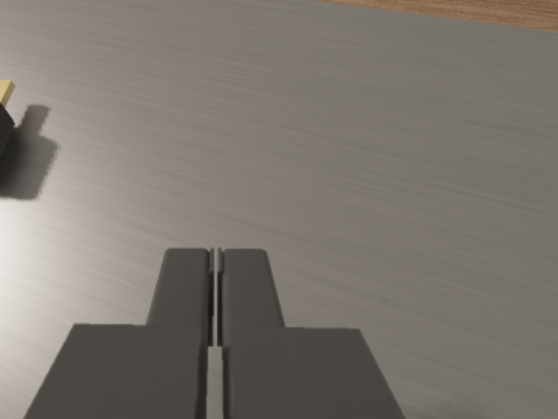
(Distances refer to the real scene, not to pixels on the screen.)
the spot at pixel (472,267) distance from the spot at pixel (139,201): 10.9cm.
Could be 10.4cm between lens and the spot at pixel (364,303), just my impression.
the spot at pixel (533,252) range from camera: 18.2cm.
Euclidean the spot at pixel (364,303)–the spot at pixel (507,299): 3.9cm.
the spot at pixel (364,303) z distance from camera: 17.9cm.
